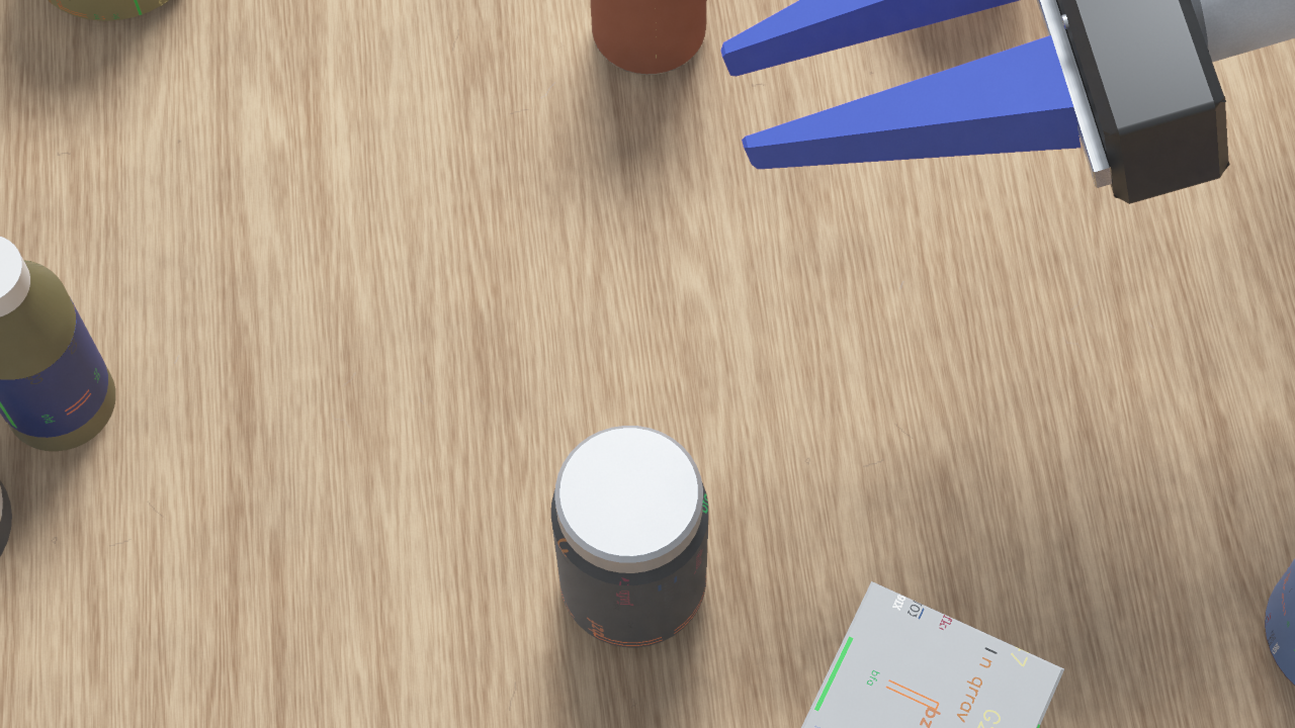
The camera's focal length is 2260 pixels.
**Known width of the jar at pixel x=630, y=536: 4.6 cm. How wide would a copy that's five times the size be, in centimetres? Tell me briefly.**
That comes to 23 cm.

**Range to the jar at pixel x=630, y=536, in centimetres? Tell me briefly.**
It's 66 cm away.

